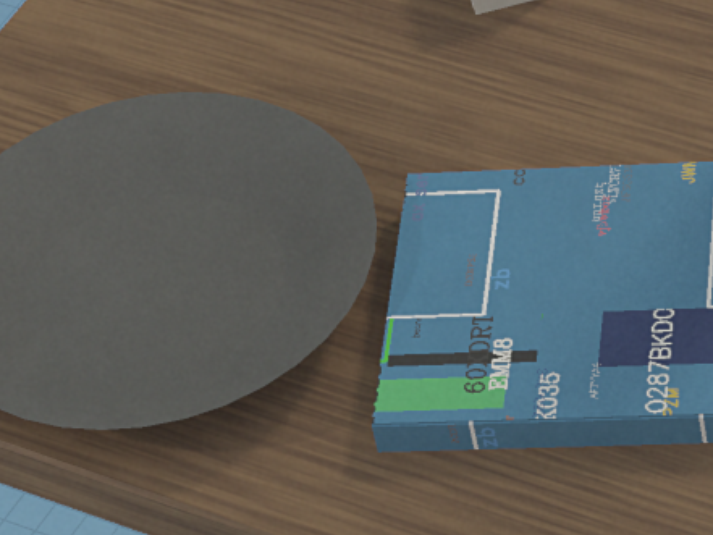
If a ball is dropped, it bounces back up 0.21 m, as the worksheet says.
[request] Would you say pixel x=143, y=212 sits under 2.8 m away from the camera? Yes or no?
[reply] Yes
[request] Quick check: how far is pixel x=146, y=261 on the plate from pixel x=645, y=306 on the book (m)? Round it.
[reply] About 0.2 m
